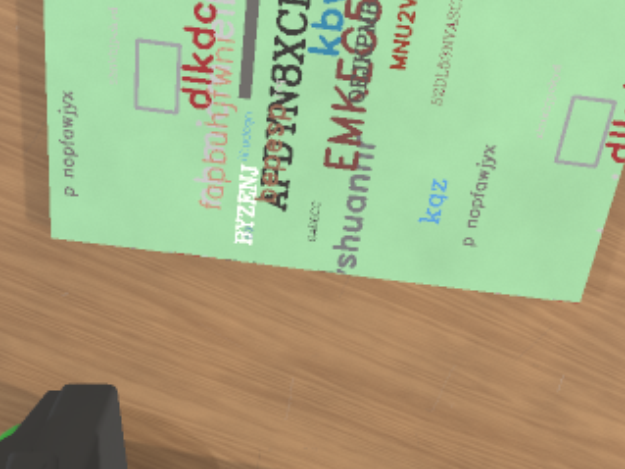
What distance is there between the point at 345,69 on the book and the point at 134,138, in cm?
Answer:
About 9.5 centimetres
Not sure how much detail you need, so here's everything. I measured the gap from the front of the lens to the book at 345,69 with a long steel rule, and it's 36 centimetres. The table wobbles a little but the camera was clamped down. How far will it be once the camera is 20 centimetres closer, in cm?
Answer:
16 centimetres
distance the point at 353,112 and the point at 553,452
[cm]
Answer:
About 23.1 centimetres
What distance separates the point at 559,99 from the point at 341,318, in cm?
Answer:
About 15.3 centimetres
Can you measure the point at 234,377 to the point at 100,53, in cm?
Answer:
About 18.5 centimetres
